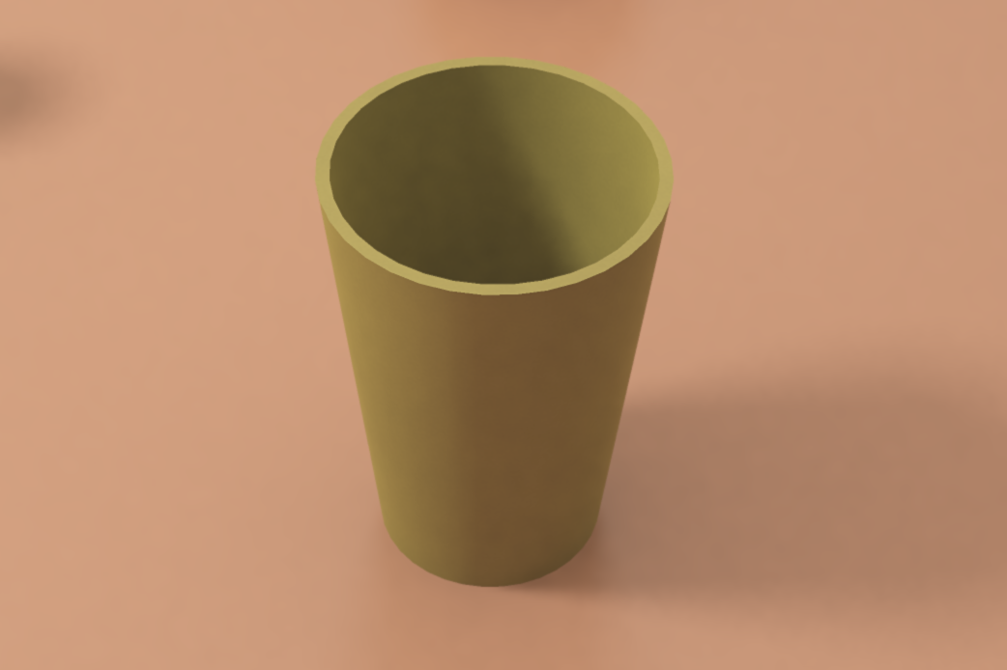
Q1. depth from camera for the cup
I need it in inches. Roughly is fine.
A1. 20

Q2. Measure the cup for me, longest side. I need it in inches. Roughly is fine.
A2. 5

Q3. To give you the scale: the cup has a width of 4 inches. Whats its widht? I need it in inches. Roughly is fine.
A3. 4

